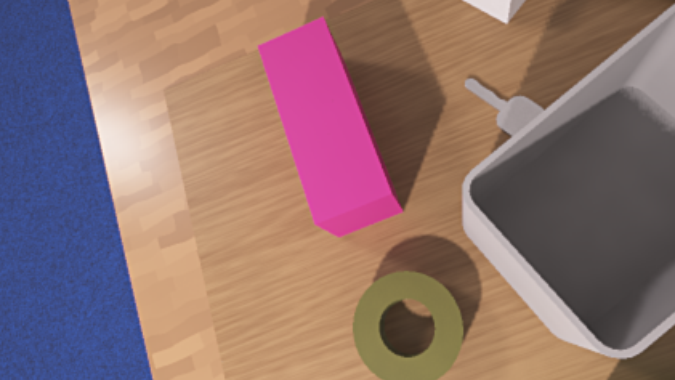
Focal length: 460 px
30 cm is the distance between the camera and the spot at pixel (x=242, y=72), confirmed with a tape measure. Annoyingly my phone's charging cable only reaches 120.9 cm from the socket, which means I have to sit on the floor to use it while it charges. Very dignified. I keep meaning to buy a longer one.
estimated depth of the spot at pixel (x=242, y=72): 30 cm
